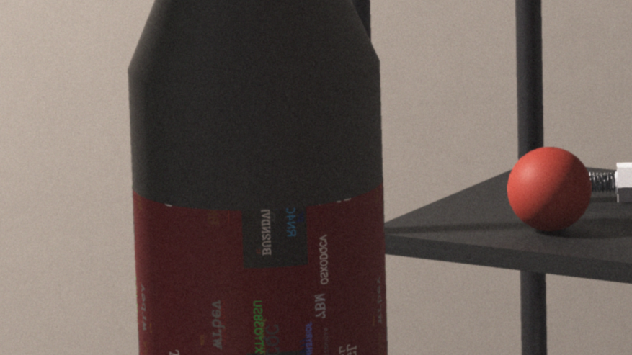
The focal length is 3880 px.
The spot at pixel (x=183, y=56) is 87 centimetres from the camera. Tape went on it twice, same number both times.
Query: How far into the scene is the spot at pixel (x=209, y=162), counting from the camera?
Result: 86.9 centimetres
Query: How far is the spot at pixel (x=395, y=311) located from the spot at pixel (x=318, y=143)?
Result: 252.5 centimetres
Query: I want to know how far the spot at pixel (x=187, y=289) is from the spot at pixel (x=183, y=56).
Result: 5.3 centimetres
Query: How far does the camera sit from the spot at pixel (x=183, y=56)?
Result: 87 centimetres
